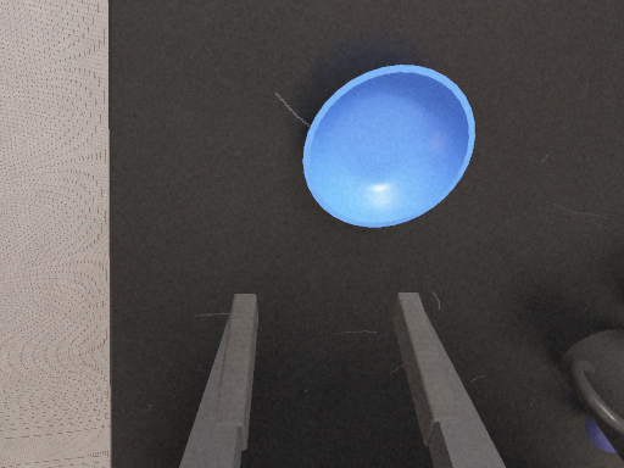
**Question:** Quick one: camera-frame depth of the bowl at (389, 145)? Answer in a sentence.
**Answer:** The camera is 222 mm from the bowl at (389, 145).

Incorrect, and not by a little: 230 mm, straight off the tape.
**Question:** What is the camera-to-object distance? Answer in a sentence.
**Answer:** That's 230 mm.

